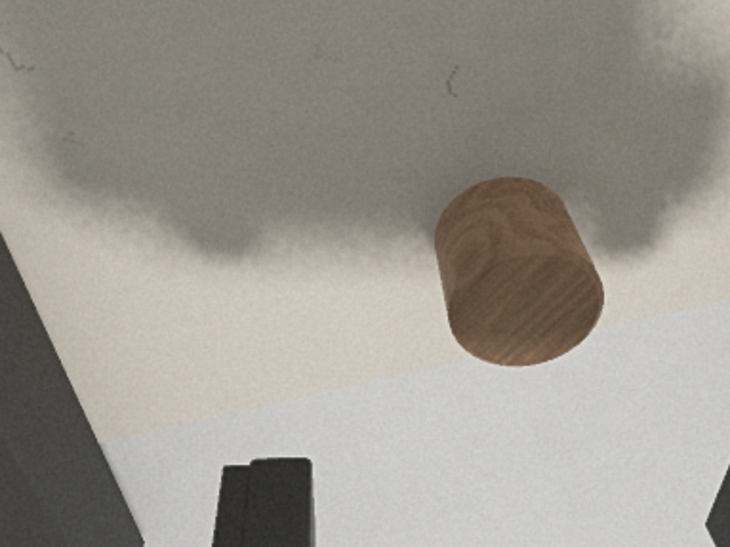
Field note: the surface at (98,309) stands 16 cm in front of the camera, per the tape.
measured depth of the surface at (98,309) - 16 cm
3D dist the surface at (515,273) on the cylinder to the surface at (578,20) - 4.4 cm
